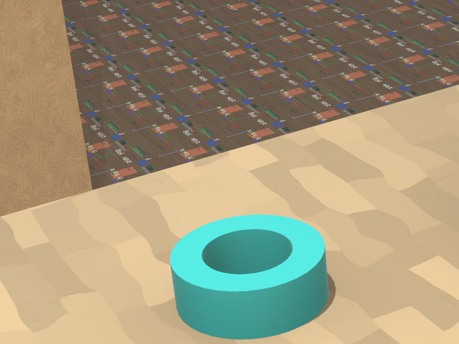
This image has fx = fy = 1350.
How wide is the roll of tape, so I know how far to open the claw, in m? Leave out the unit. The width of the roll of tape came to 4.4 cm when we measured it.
0.044
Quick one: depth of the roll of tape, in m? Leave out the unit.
0.373
